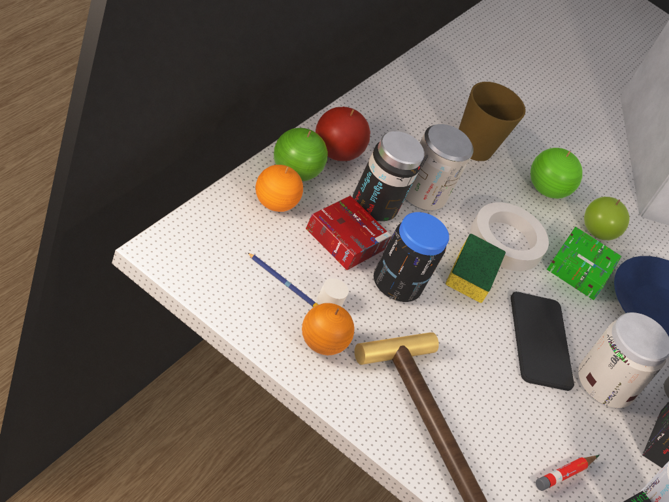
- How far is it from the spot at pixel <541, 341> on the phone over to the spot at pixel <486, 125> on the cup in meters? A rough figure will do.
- 0.4m
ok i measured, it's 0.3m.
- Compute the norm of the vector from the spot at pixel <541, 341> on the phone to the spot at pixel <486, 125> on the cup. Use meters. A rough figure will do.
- 0.3m
